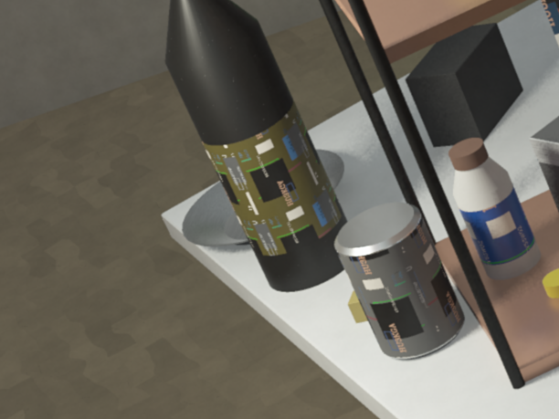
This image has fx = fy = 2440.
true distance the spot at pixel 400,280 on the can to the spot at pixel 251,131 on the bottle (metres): 0.2
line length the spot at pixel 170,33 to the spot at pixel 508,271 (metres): 0.4
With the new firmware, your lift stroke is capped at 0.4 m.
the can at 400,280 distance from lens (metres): 1.9
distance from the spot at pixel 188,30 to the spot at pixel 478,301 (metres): 0.4
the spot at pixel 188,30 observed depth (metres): 2.1
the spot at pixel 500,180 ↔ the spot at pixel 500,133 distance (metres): 0.3
